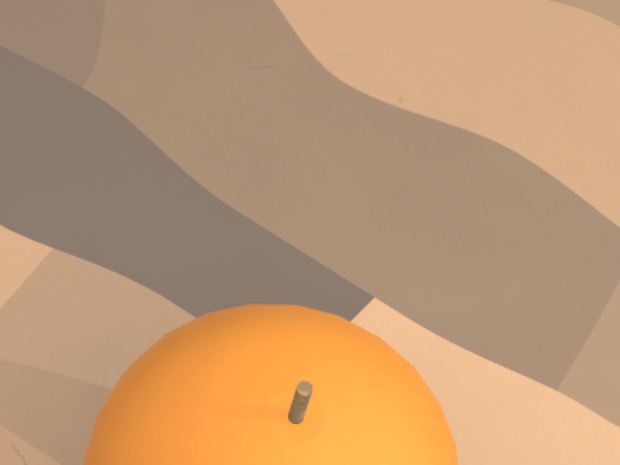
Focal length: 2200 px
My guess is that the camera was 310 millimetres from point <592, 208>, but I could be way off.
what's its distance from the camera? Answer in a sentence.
The distance from the camera to point <592, 208> is 444 millimetres.
